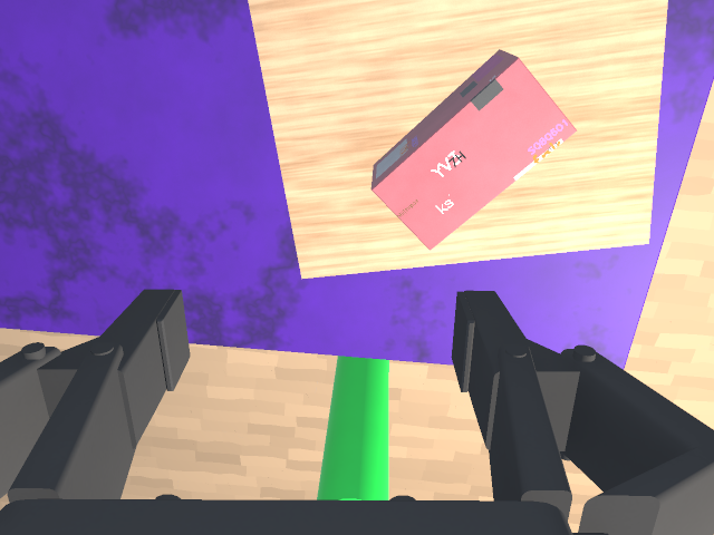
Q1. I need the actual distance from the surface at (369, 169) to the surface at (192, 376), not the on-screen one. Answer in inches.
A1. 46.3 inches

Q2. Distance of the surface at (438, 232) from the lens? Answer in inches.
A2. 18.2 inches

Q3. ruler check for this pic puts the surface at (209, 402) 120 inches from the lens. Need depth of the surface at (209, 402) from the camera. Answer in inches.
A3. 120 inches

